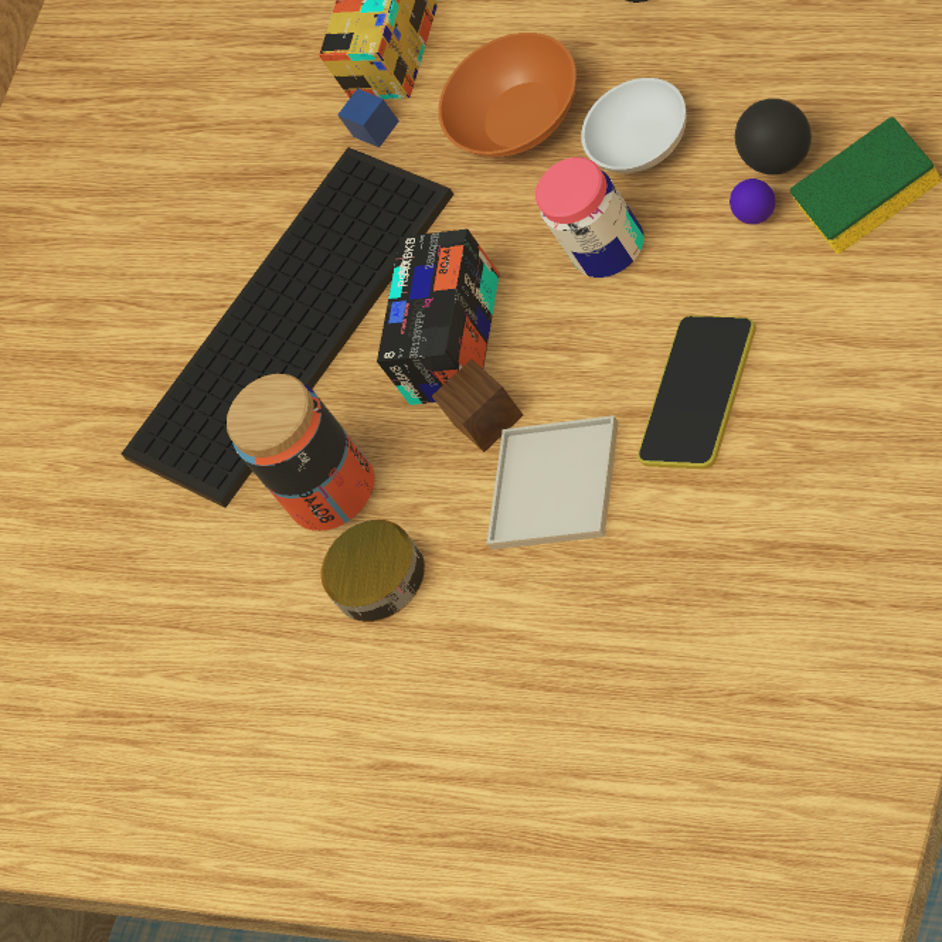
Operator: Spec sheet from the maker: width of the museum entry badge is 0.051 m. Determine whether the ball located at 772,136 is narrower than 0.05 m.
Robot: no
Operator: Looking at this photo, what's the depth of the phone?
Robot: 3.63 m
